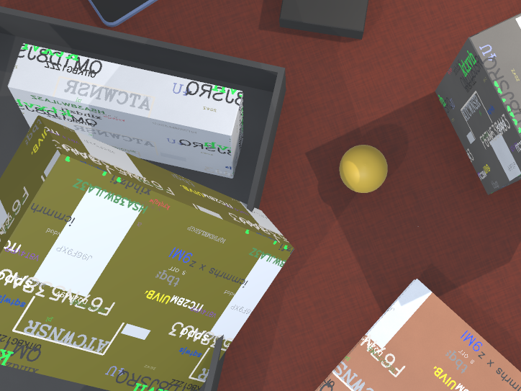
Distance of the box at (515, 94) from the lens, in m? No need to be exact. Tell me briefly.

About 0.67 meters from the camera.

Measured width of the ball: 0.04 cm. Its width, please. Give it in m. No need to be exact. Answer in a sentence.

About 0.04 meters, going by the photo. Is 0.04 cm a typo?

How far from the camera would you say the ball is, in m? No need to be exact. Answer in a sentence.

The depth is 0.79 meters.

